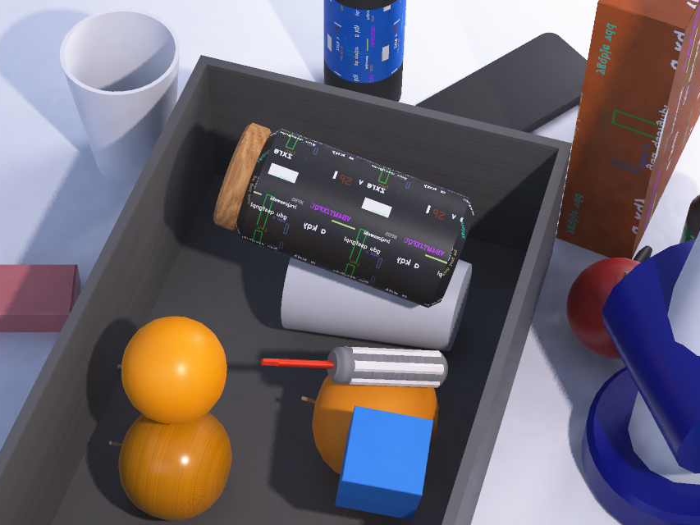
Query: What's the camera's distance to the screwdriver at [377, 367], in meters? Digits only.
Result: 1.003
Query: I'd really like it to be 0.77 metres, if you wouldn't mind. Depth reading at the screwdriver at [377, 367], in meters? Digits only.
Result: 1.003
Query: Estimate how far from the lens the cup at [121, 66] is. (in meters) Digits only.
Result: 1.219
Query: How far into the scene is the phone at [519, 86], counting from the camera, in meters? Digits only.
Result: 1.284
